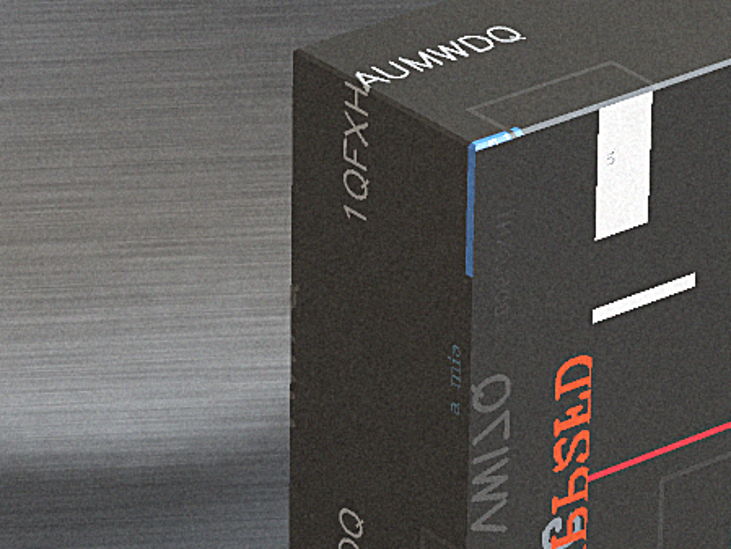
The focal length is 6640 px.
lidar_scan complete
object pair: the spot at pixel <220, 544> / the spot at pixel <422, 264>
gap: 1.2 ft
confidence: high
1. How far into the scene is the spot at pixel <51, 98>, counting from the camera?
4.8 ft
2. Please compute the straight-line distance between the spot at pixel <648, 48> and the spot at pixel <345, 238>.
0.2 ft
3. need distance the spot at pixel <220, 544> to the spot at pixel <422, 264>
1.2 ft
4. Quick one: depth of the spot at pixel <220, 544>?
4.9 ft
